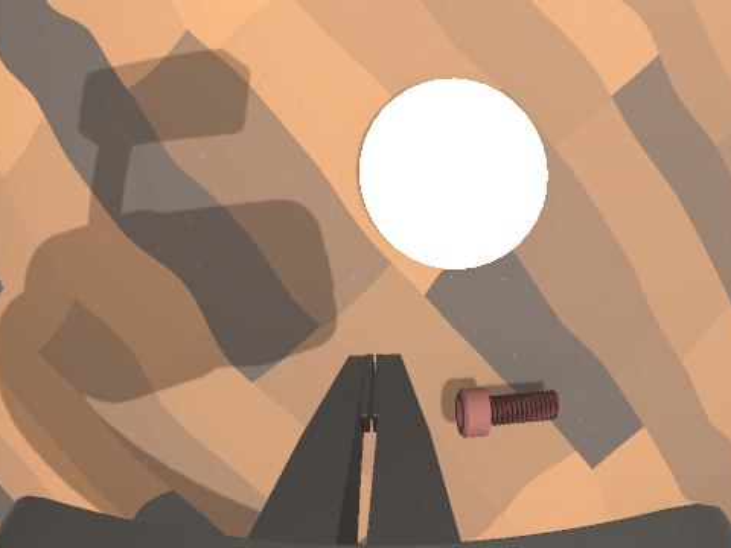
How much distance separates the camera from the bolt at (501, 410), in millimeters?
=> 202
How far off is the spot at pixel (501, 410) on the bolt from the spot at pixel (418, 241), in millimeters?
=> 90
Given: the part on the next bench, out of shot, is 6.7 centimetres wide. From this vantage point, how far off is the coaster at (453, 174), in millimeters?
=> 198
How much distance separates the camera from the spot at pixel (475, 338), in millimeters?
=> 215
